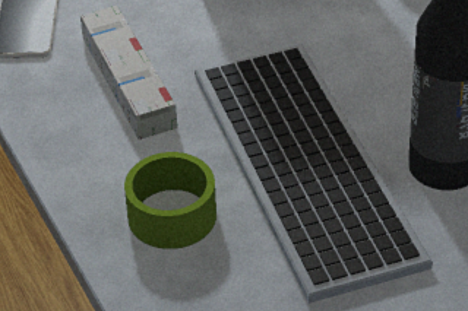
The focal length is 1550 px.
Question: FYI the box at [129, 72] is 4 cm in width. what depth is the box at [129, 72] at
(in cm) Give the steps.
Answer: Actual size ≈ 4.0 cm (your figure)
Endpoints: (107, 83), (148, 60)
Size in the image = √((148 - 107)² + (83 - 60)²) = 47 px
Distance = focal length · actual size / size in the image = 1550 · 4.0 / 47 = 131.9 cm
